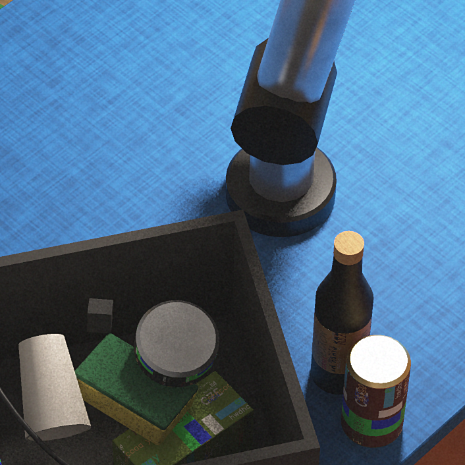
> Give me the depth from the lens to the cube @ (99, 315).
Looks like 2.28 metres.
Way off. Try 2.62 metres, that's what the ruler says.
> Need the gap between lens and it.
The depth is 2.62 metres.
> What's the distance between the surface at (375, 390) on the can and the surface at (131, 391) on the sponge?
It comes to 0.28 metres.
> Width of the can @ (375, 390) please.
0.07 metres
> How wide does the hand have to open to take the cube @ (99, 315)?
0.03 metres
